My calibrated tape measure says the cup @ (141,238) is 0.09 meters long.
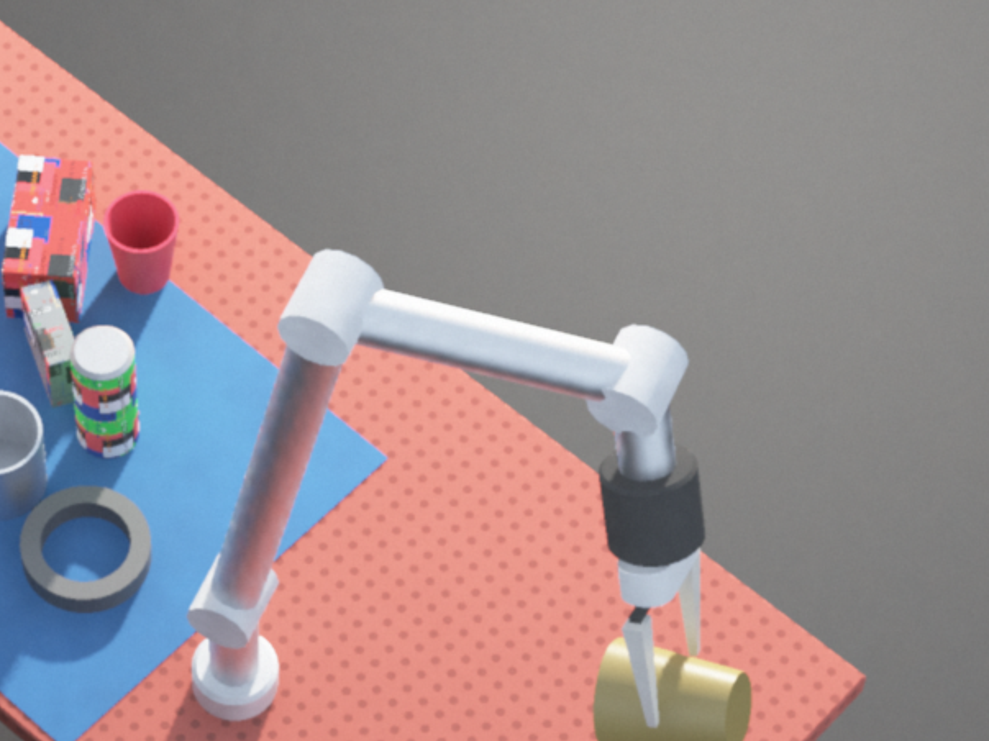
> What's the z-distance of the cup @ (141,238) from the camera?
3.38 meters.
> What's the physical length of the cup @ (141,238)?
0.09 meters.
